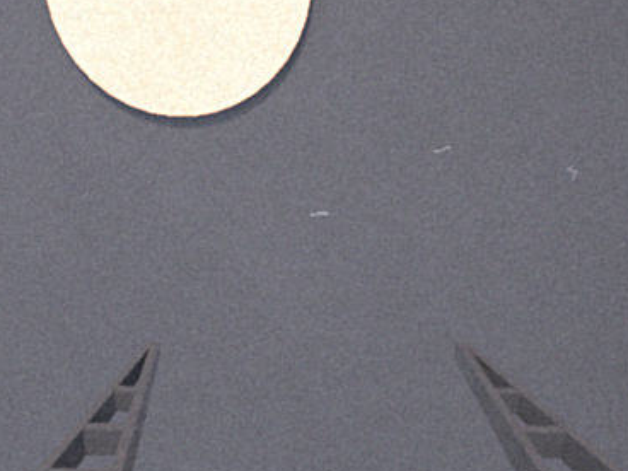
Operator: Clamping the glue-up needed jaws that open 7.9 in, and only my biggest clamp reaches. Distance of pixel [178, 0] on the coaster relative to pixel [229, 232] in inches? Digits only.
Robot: 3.6
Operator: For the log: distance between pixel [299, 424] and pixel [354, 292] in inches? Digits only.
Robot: 2.8
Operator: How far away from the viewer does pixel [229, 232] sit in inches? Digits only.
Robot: 10
